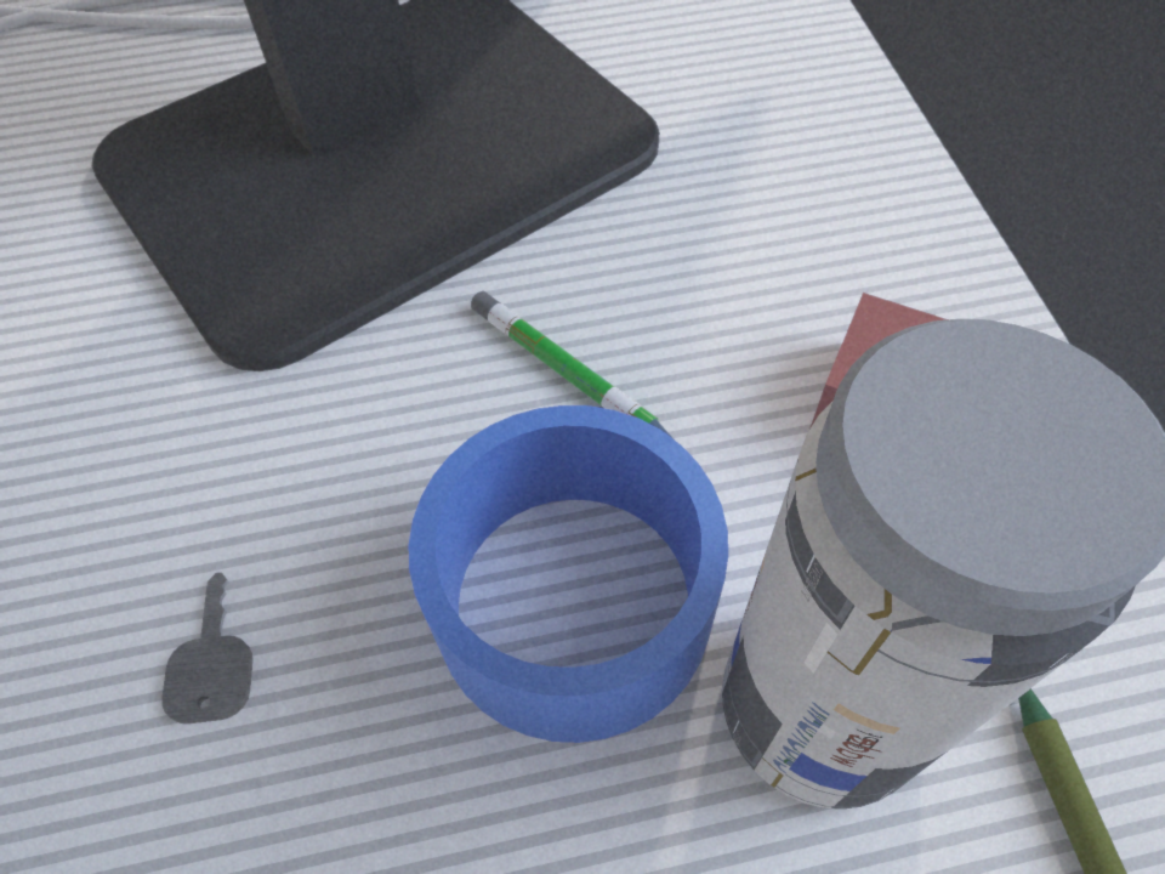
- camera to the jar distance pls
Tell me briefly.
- Roughly 5.5 inches from the viewpoint.
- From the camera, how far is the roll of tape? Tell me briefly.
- Maybe 11.9 inches.
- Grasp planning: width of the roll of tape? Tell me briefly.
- Probably around 3.5 inches.
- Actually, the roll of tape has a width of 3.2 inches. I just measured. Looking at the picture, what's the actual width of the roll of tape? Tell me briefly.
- 3.2 inches wide.
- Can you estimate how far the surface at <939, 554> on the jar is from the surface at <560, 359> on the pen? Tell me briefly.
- Straight line: 7.8 inches.
